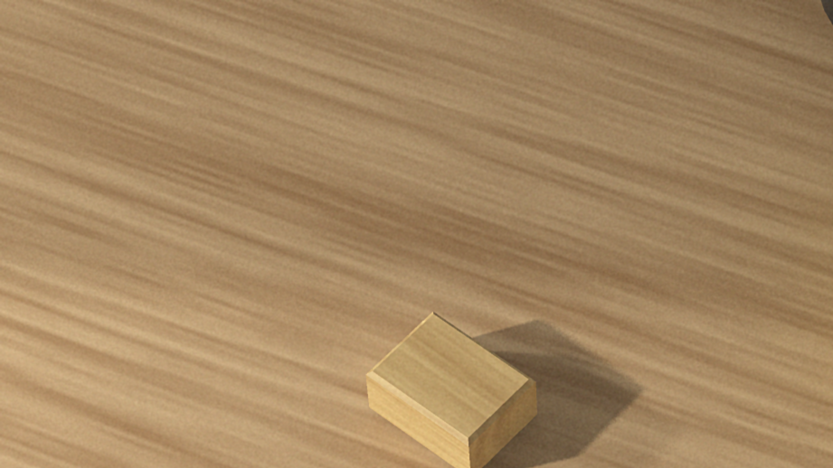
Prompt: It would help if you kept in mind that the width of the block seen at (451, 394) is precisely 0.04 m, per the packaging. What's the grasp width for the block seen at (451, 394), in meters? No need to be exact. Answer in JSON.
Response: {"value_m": 0.04}

